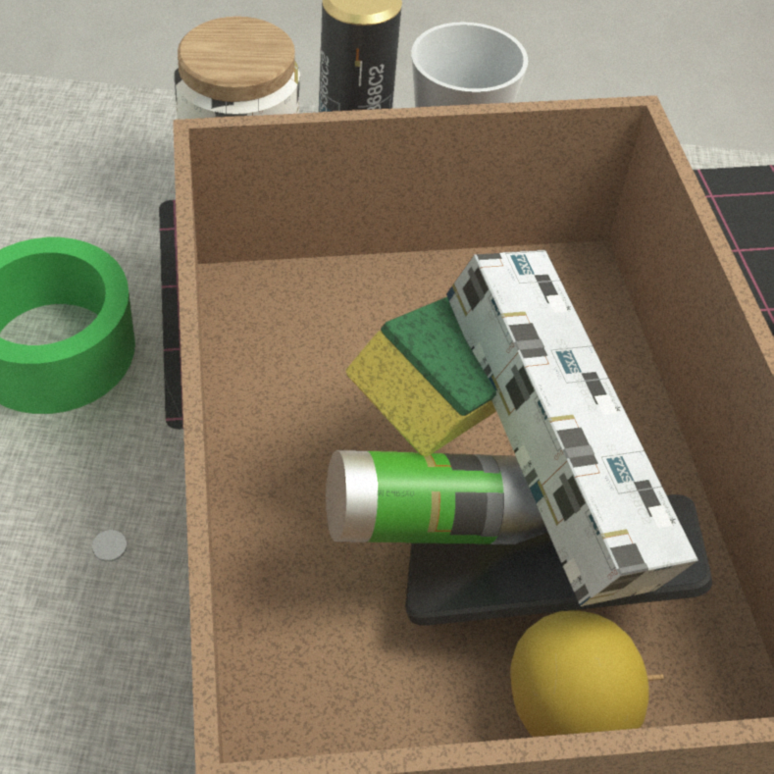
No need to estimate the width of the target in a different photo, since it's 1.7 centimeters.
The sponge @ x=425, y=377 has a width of 5.9 centimeters.
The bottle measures 4.3 centimeters across.
